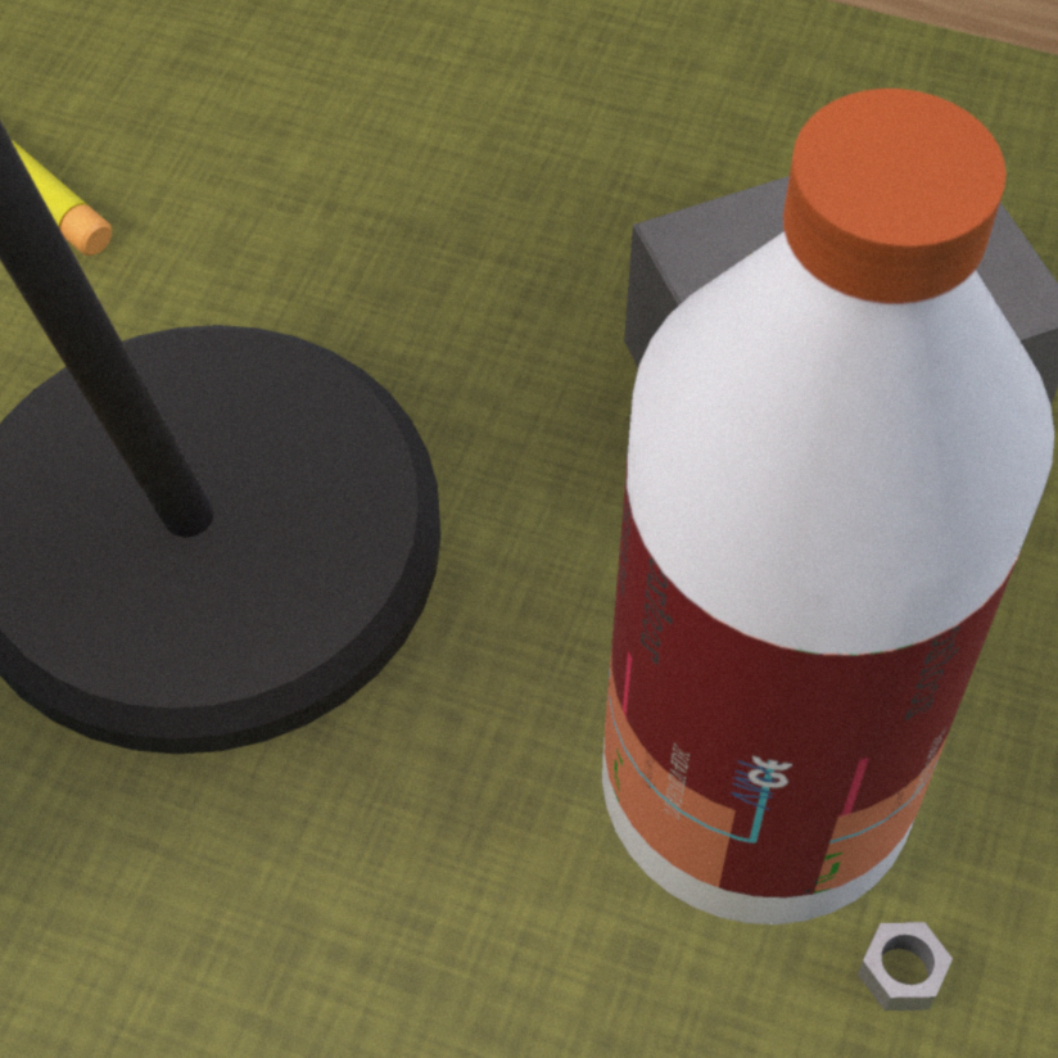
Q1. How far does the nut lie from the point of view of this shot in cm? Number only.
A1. 43.3

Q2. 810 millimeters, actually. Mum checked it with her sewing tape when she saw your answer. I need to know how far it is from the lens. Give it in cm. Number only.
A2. 81

